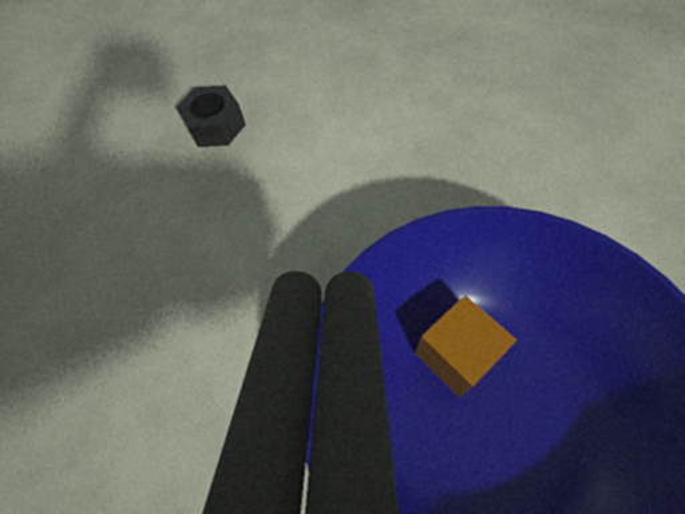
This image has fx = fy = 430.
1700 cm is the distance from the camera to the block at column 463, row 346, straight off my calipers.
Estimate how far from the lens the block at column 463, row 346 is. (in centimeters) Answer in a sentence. I think there's been a mix-up: it looks like 16.3 cm, not 1700 cm.
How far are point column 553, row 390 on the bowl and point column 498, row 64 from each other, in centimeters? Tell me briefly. 20.4 cm
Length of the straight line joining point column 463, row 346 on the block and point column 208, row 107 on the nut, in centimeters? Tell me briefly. About 20.4 cm.
